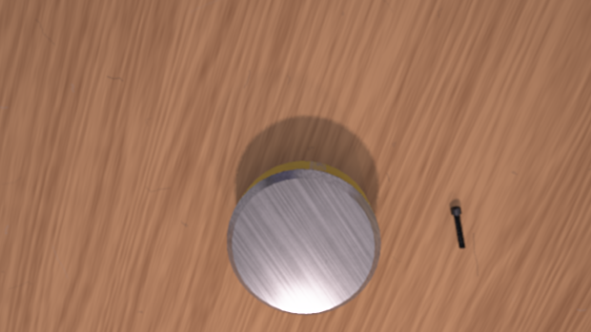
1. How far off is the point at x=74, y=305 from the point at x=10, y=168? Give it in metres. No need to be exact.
0.1 m
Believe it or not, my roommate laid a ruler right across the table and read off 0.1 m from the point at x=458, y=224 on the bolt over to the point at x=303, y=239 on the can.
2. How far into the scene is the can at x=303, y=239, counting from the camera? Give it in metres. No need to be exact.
0.21 m
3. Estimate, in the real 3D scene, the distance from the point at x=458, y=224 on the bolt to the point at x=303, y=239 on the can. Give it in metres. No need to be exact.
0.1 m
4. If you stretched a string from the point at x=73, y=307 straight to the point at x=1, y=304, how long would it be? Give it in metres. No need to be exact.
0.05 m
